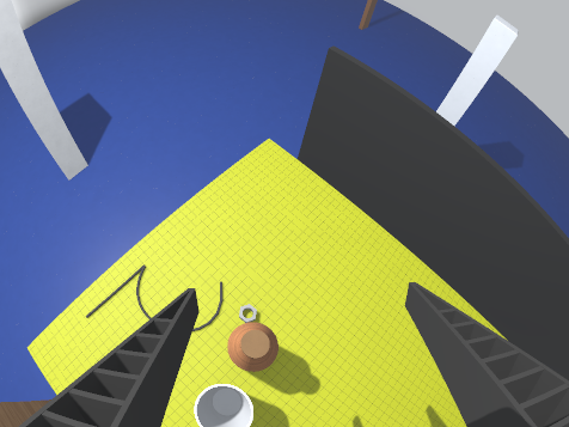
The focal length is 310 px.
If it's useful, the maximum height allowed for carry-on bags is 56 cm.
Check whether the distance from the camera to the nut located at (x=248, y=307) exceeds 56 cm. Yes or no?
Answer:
no
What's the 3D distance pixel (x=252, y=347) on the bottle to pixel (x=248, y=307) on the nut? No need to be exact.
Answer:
17 cm
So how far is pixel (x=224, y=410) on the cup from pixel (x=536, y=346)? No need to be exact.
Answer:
90 cm
